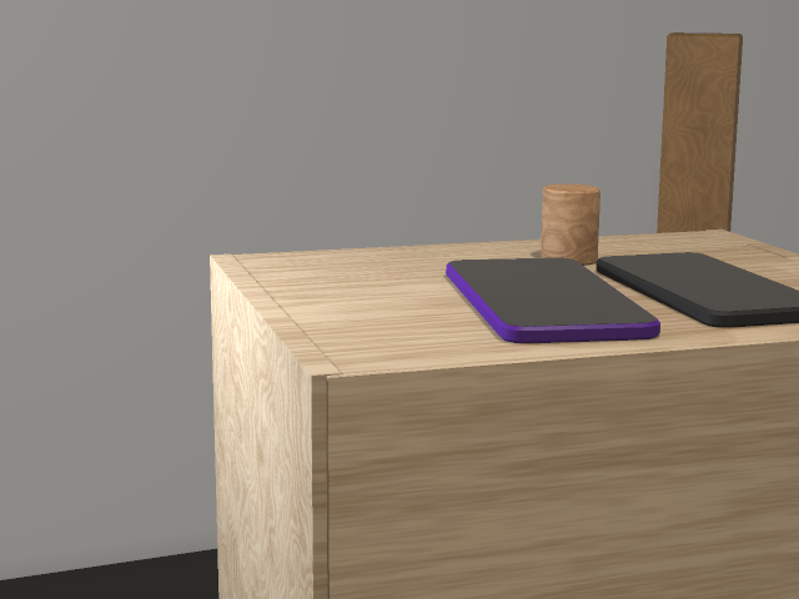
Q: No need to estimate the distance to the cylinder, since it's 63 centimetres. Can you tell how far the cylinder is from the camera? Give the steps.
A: Distance from the camera = 63.0 cm (from the question)
Answer: 63.0 cm
